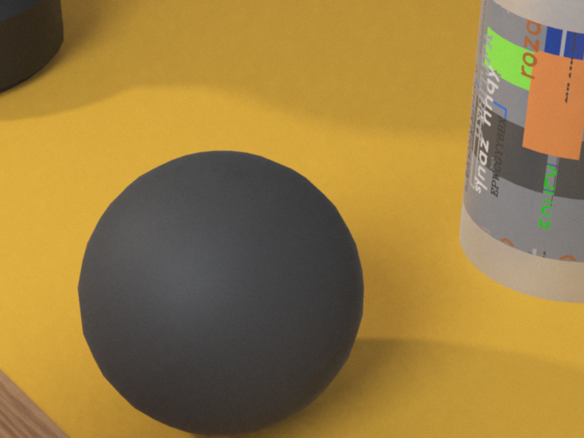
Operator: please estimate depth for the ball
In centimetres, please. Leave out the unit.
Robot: 26.5
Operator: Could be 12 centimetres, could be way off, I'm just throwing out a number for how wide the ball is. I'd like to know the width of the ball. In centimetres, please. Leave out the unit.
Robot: 6.8
